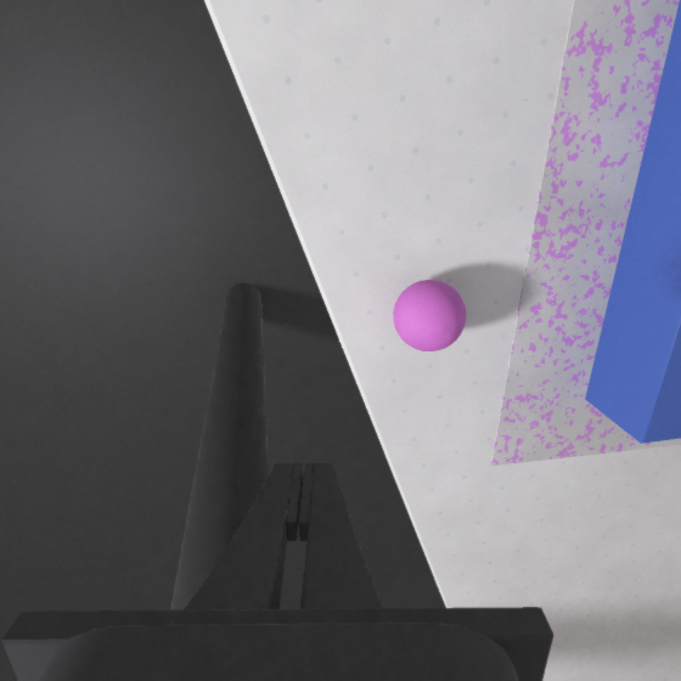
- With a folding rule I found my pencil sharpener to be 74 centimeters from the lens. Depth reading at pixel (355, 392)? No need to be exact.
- 136 centimeters
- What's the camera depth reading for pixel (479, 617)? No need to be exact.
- 8 centimeters
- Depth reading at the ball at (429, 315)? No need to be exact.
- 25 centimeters
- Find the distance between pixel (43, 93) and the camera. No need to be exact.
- 94 centimeters
